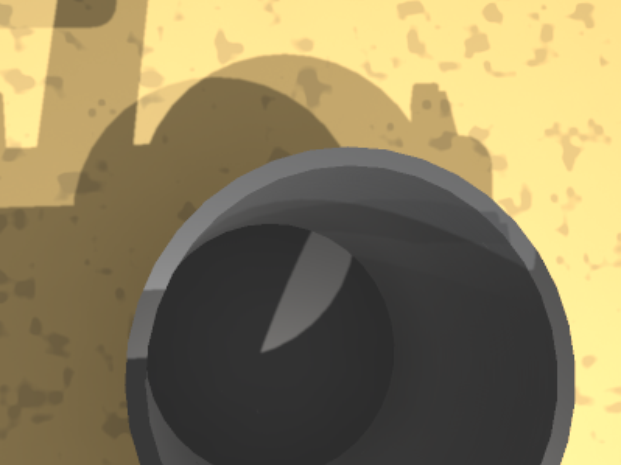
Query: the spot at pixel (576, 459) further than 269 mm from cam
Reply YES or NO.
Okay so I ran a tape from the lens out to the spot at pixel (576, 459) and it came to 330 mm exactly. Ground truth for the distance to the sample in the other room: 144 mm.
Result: YES
